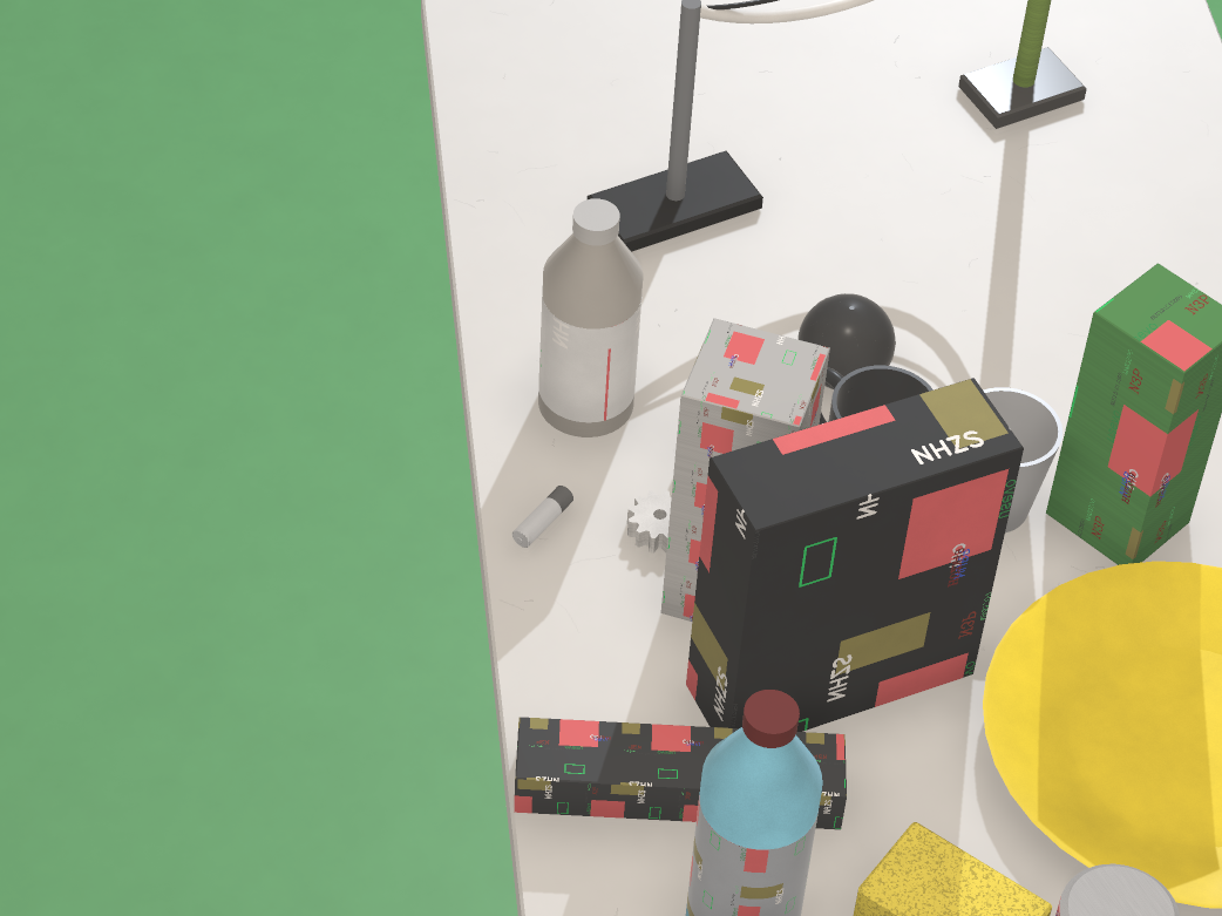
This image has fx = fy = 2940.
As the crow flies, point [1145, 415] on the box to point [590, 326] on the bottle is 0.4 m.
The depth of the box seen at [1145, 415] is 1.8 m.
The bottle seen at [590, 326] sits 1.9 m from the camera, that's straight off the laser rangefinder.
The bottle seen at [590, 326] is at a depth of 1.9 m.
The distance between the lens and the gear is 1.9 m.
